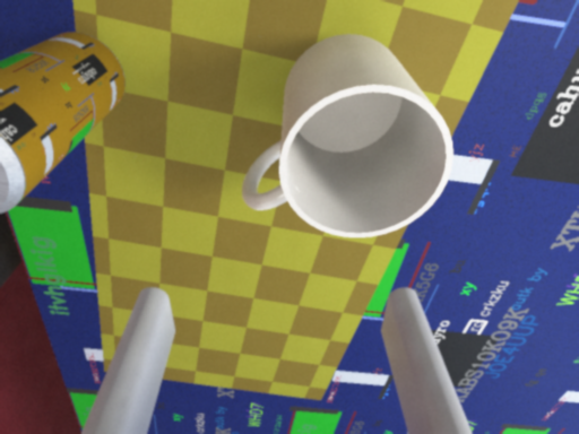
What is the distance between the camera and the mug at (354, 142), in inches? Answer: About 11.7 inches
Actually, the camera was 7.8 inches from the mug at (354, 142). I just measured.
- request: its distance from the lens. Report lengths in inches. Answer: 7.8 inches
